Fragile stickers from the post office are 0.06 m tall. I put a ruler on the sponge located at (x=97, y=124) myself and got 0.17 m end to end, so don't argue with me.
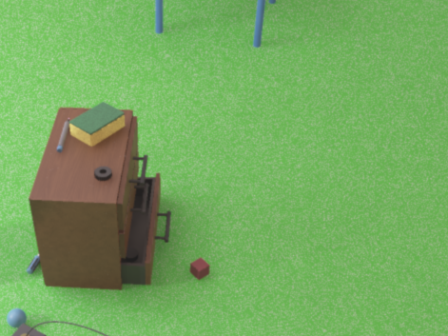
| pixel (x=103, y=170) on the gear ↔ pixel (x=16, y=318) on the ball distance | 0.51 m |
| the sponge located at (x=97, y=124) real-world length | 0.17 m |
